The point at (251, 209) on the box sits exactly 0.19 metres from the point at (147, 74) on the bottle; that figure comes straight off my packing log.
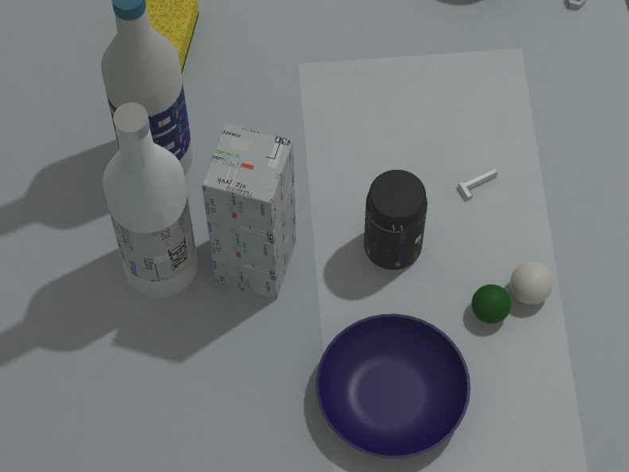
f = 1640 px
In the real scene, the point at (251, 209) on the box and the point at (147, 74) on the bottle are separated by 0.19 metres, point to point.
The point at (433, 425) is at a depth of 1.8 metres.
